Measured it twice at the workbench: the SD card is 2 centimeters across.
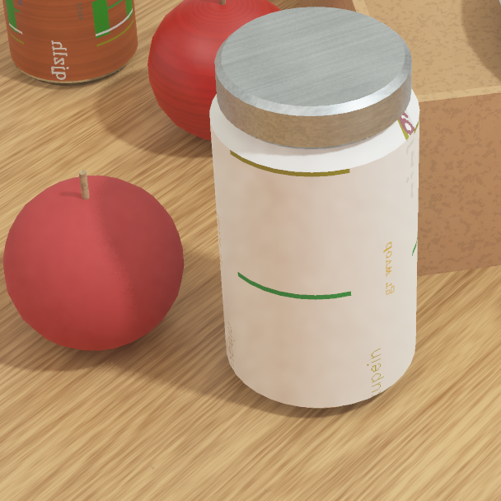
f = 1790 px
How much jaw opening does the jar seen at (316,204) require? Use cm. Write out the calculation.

Distance from the camera ~ 55.4 cm
Endpoints: (216, 207), (417, 207)
Apparent size = 417 - 216 = 201 px
Real size = distance from the camera * apparent size / focal length = 55.4 * 201 / 1790 = 6.2 cm
